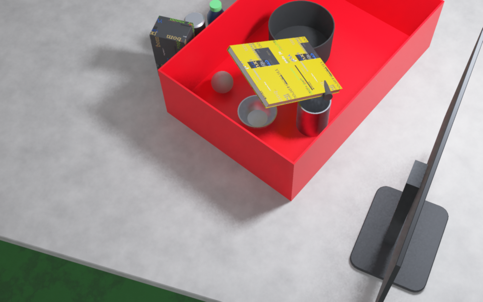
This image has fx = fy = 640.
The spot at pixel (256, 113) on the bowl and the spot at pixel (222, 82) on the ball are 0.12 meters apart.
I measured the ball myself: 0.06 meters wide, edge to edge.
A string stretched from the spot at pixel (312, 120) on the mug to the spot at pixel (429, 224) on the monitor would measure 0.39 meters.
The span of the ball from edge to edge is 0.06 meters.
